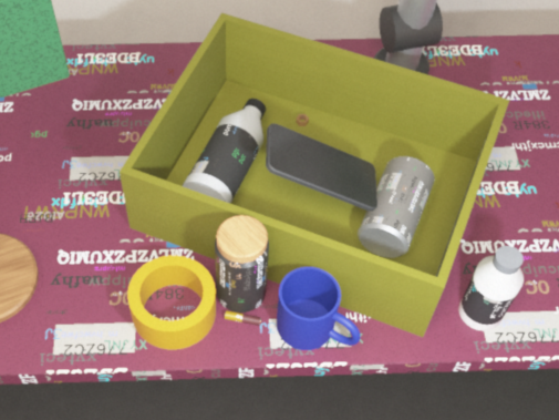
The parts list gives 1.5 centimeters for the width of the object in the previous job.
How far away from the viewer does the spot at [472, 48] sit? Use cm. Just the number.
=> 130.2
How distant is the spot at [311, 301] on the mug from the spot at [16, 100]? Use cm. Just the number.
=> 53.5
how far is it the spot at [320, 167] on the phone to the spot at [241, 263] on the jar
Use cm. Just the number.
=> 17.3
